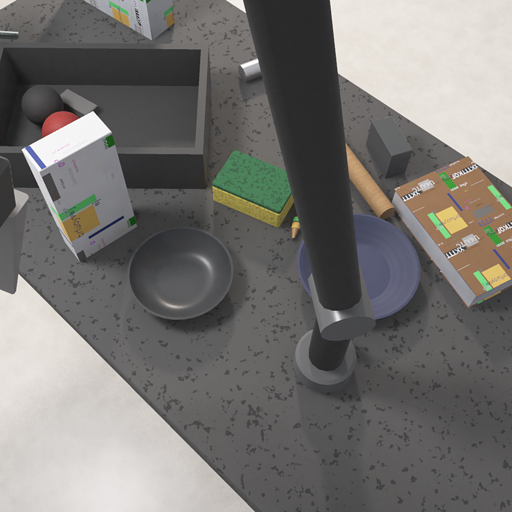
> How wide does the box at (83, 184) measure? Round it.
0.09 m
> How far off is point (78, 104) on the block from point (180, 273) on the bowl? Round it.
0.32 m
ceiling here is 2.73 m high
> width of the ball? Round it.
0.06 m
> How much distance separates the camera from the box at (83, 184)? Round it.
0.73 m
